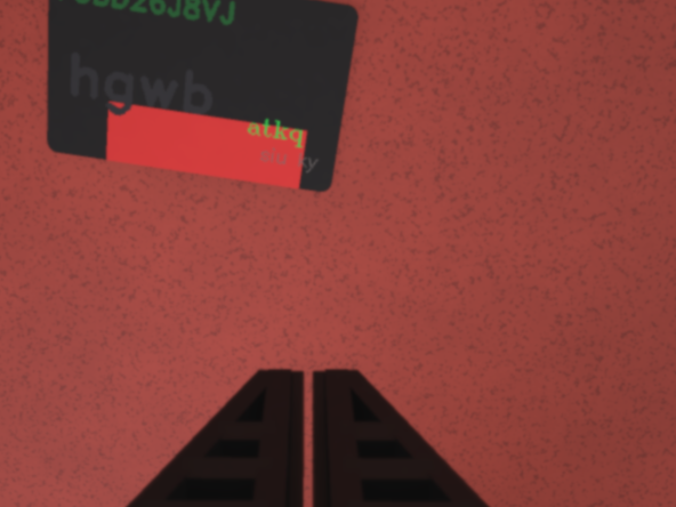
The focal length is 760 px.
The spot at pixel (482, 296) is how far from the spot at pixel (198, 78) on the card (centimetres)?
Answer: About 10.9 centimeters.
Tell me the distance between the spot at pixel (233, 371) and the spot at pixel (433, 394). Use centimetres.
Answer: About 6.7 centimeters.
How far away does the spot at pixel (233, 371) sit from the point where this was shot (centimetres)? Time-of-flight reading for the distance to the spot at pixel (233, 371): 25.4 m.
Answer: 25.4 m can't be right. It looks like about 25.4 centimeters.
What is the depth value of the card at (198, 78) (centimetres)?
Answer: About 21.6 centimeters.
